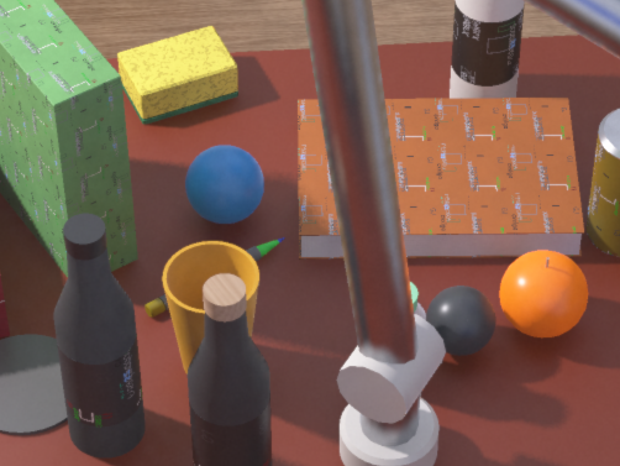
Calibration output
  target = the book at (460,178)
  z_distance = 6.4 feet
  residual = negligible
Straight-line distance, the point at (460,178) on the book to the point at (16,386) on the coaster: 1.4 feet.
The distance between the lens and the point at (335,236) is 6.3 feet.
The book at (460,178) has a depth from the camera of 6.4 feet.
